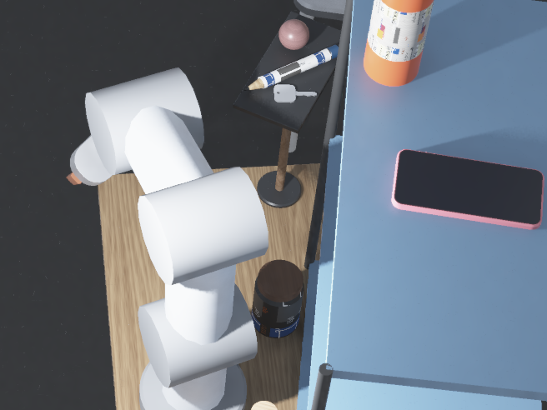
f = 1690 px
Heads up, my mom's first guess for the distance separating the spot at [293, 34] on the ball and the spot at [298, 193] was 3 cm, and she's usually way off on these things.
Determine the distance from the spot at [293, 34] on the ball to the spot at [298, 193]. 30 cm.
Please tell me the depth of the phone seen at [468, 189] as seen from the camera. 171 cm.
